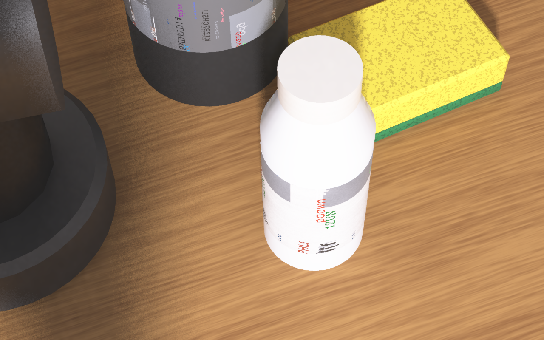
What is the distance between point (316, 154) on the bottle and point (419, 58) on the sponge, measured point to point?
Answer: Approx. 12cm
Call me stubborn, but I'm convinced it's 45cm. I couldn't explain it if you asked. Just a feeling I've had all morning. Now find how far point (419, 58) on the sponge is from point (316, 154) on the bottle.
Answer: Approx. 12cm
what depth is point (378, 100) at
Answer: Approx. 46cm
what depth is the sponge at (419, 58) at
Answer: Approx. 47cm
